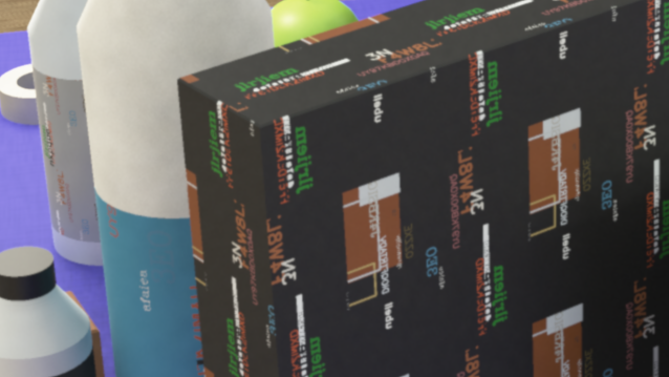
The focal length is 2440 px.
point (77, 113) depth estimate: 134.7 centimetres
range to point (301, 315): 89.7 centimetres
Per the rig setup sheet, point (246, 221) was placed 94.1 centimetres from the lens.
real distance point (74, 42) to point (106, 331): 16.8 centimetres
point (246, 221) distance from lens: 94.1 centimetres
